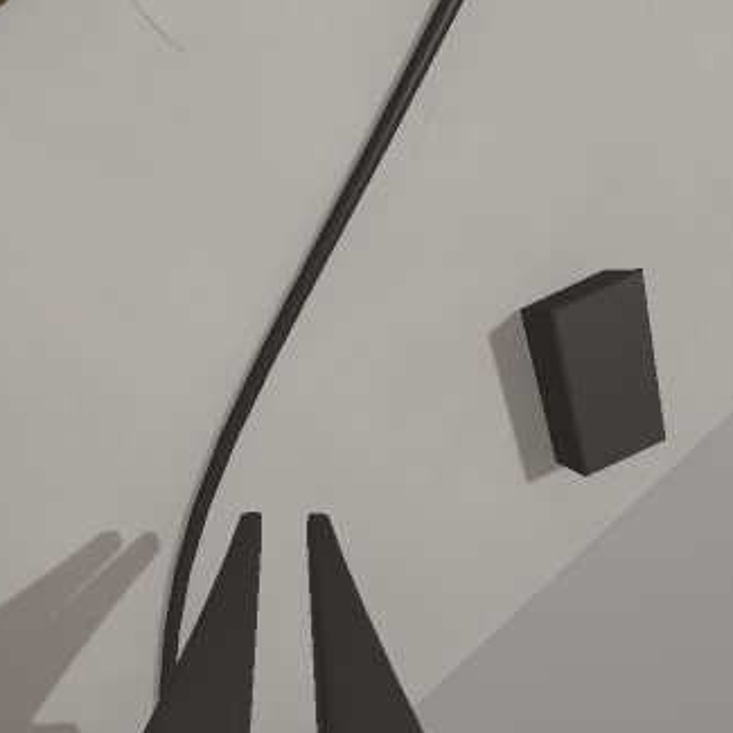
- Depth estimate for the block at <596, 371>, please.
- 15.9 cm
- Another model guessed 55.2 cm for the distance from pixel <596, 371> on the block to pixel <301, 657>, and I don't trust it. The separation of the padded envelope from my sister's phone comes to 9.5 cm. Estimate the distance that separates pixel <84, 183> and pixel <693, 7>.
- 15.9 cm
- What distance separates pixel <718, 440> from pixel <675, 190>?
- 8.7 cm
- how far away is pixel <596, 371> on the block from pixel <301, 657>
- 13 cm
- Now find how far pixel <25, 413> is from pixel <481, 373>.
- 13.1 cm
